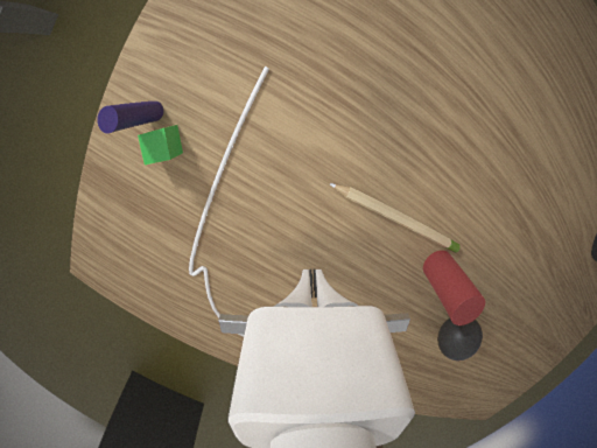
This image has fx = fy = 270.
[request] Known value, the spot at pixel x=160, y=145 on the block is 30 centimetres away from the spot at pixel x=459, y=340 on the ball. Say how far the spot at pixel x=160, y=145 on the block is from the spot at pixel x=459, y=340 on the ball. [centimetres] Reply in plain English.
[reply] It's 30 centimetres.
